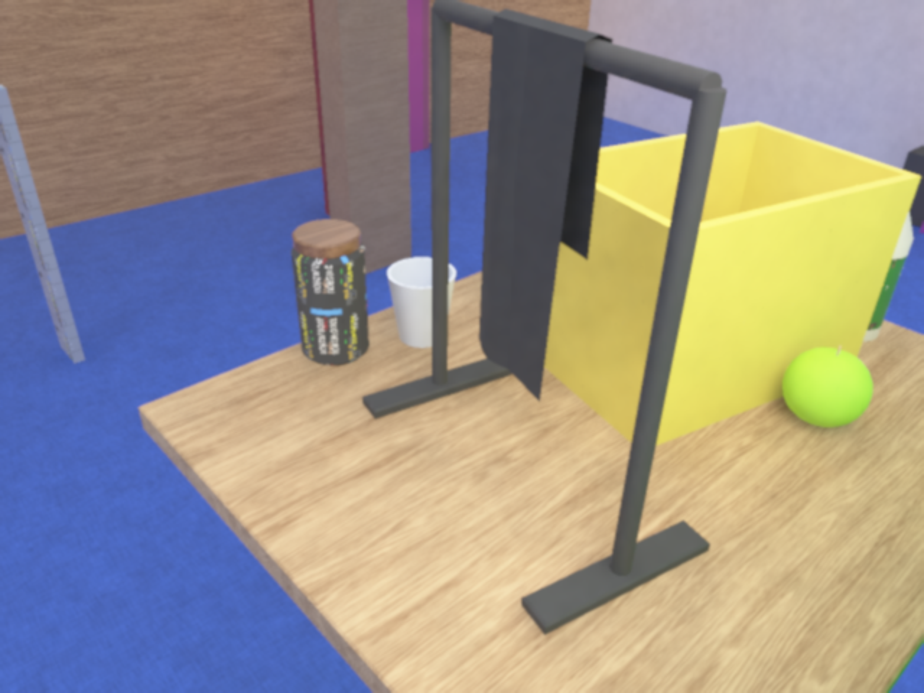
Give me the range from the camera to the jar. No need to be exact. 77 cm
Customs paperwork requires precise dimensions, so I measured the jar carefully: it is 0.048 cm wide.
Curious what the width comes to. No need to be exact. Roughly 7 cm. The 0.048 cm figure must have the wrong number or unit.
